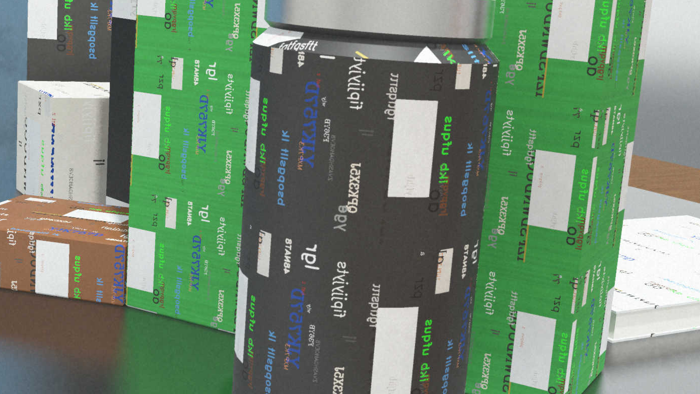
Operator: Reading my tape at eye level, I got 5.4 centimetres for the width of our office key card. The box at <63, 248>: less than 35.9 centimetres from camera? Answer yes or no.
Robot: no
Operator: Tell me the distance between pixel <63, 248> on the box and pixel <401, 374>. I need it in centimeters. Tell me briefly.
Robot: 20.8 centimetres or so.
